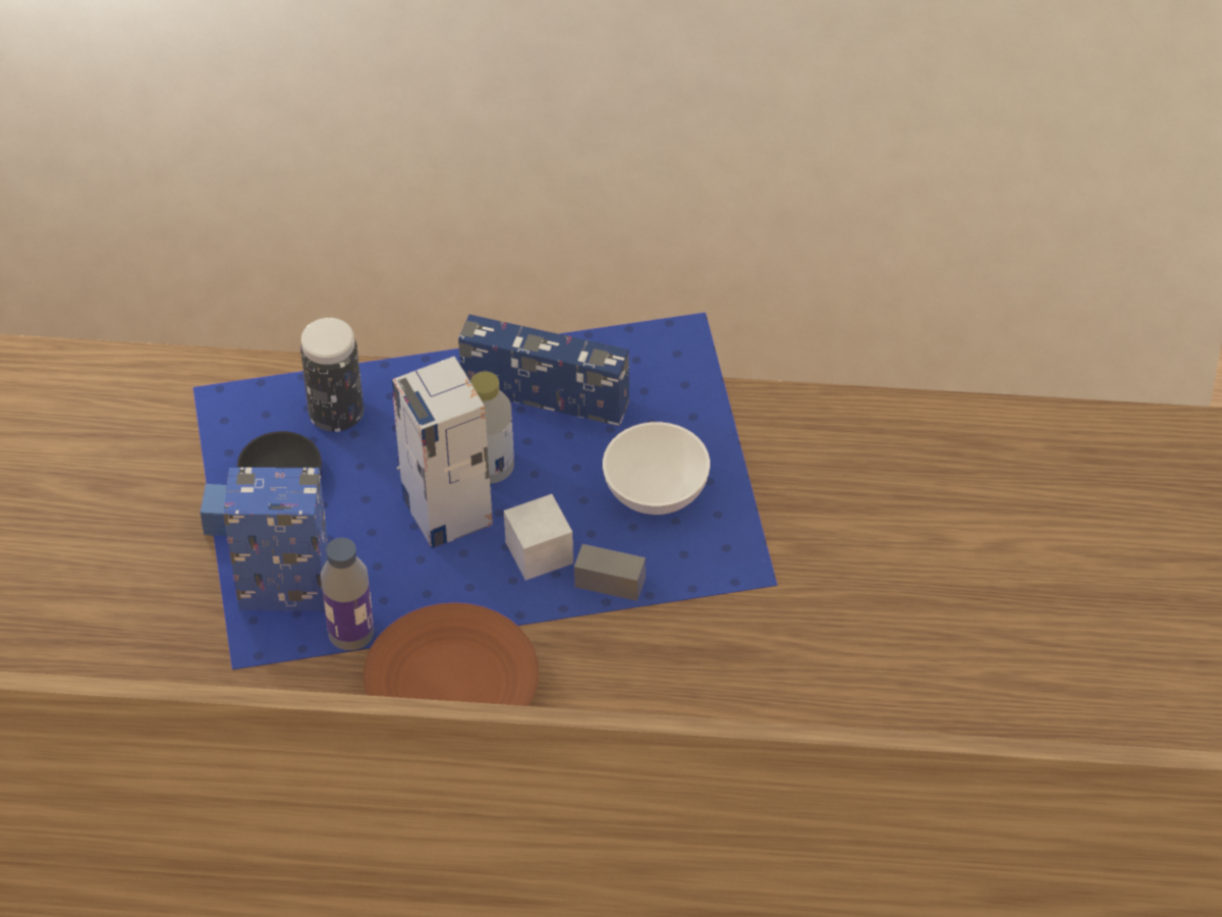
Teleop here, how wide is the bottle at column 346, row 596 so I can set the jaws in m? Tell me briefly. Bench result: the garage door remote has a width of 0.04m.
Probably around 0.05m.

